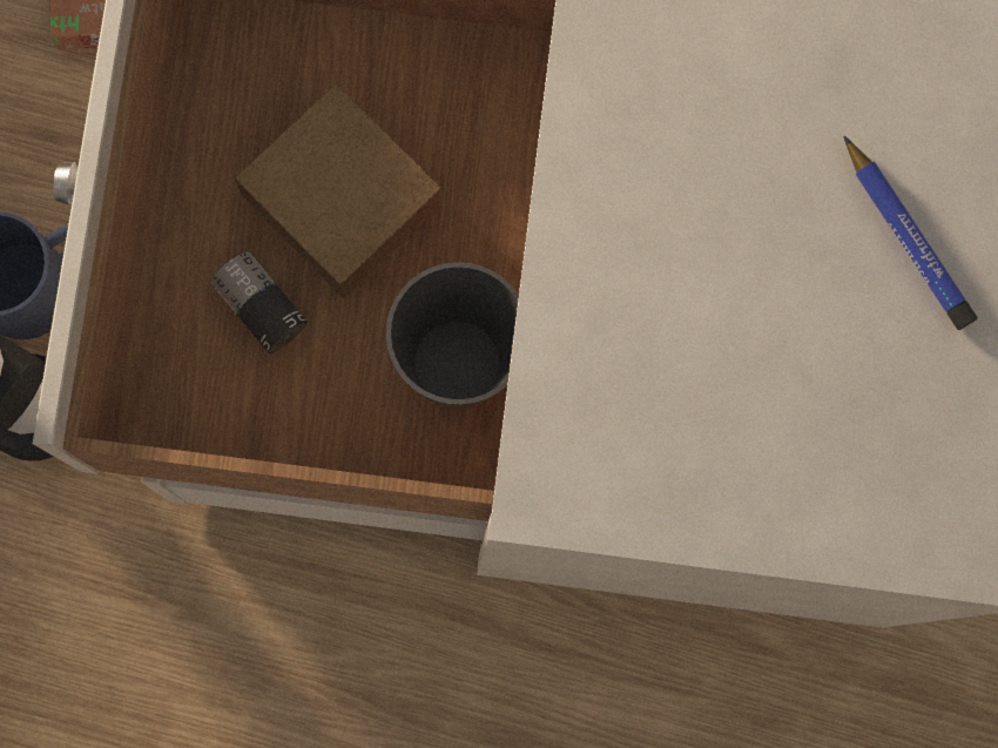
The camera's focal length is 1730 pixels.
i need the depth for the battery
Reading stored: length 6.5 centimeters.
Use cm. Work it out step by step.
Physical span ≈ 6.5 cm (from the question)
Edge pixels: (227, 264), (290, 341)
Span in the image = sqrt((290 - 227)^2 + (341 - 264)^2) = 99 px
Distance from the camera = focal length * physical span / span in the image = 1730 * 6.5 / 99 = 113.6 cm
